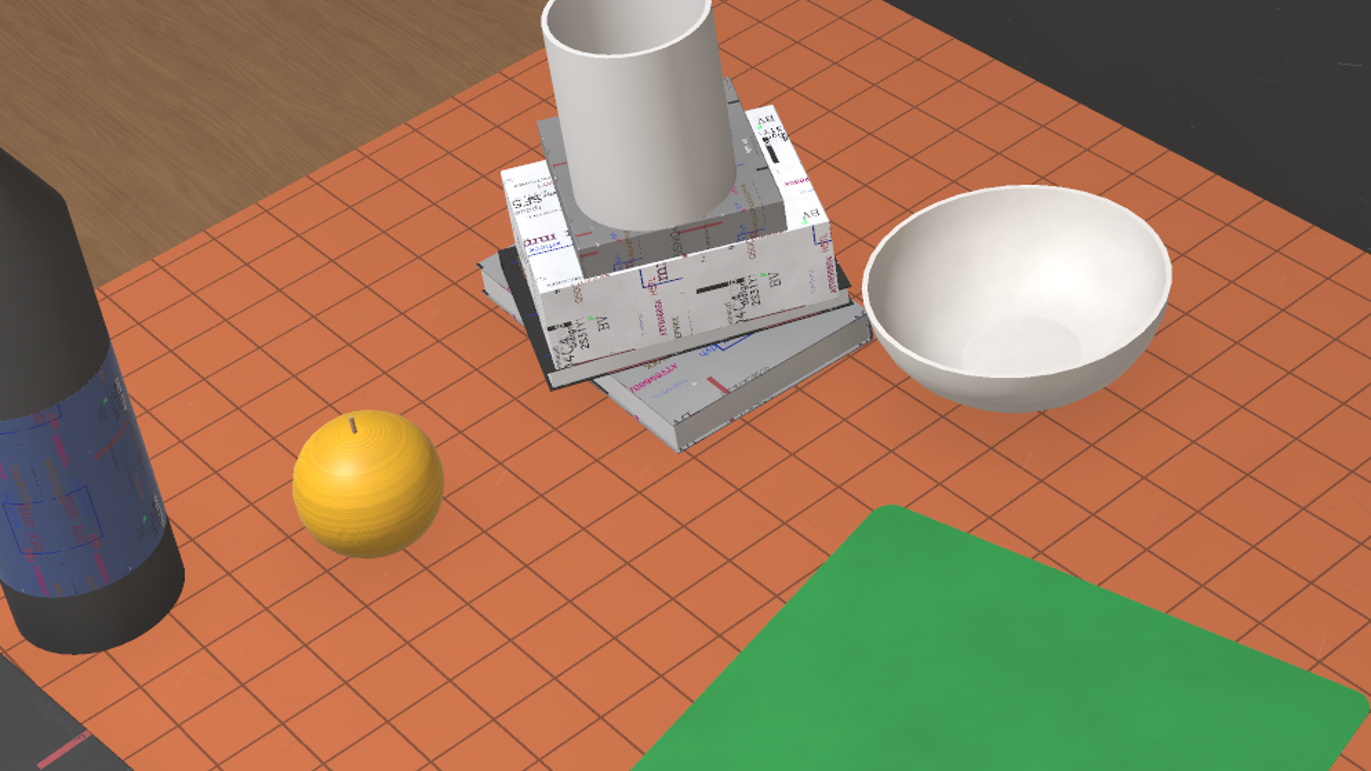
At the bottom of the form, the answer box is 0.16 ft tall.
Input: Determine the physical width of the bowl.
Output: 0.5 ft
